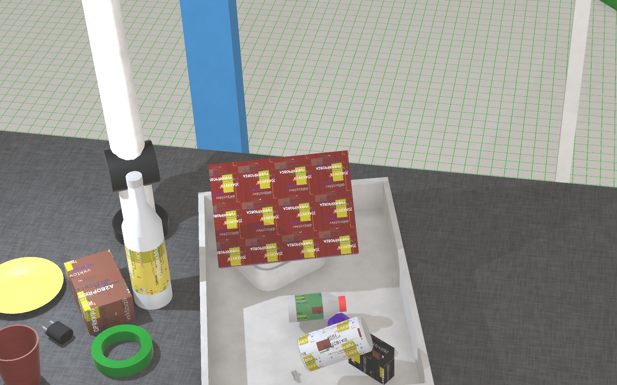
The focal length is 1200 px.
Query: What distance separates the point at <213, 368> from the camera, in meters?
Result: around 2.21 meters
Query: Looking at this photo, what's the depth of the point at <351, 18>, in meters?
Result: around 4.97 meters
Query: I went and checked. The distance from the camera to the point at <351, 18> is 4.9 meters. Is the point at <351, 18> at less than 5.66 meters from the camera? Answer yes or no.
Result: yes
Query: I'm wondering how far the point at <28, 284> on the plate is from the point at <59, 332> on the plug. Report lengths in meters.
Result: around 0.18 meters
